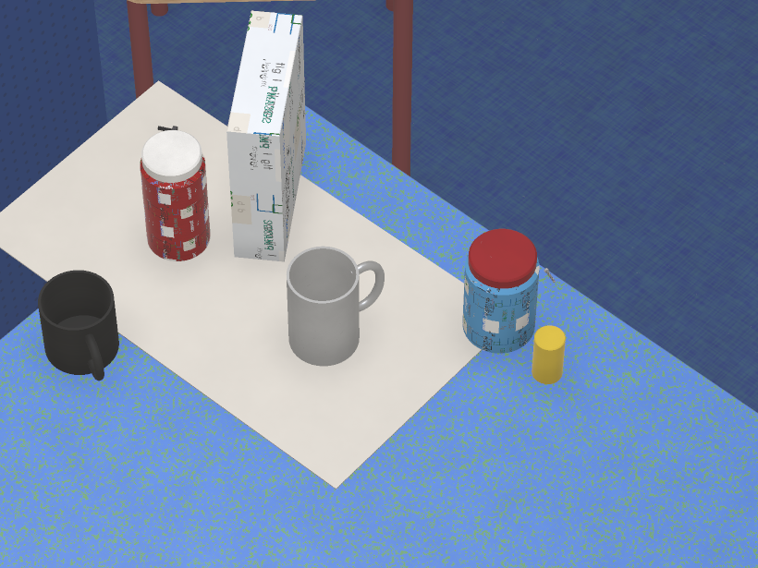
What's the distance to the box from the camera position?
9.9 feet
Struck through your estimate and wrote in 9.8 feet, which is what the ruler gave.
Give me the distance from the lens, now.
9.8 feet
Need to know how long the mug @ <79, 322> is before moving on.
0.4 feet
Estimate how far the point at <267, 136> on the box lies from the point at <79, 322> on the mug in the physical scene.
1 foot
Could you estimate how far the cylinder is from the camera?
9.9 feet
